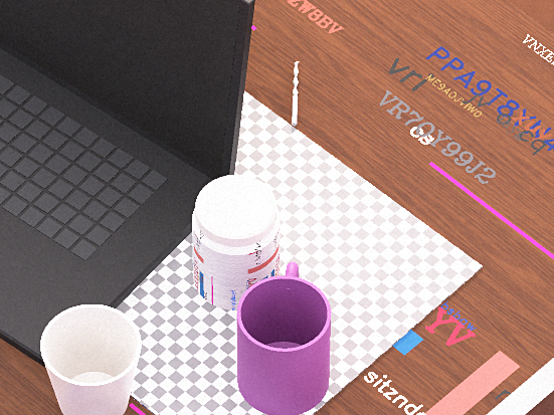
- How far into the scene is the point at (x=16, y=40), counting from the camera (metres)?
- 3.73 meters
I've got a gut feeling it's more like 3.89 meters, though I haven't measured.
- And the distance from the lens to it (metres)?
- 3.73 meters
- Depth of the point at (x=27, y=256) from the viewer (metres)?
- 3.62 meters
